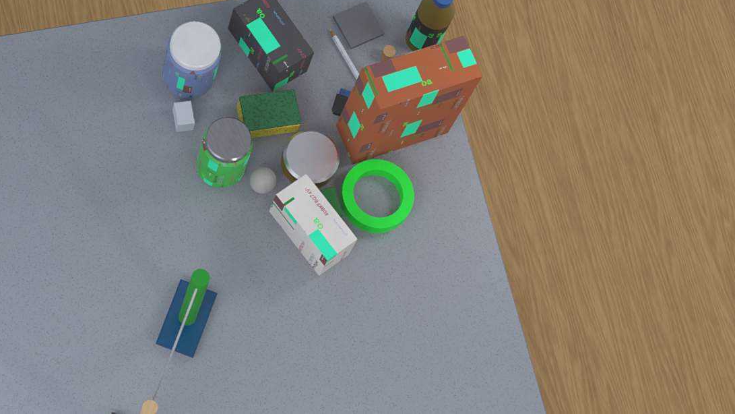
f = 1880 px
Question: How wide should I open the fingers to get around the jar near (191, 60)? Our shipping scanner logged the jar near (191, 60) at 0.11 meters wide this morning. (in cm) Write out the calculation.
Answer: Actual size ≈ 11.0 cm (your figure)
Answer: 11.0 cm
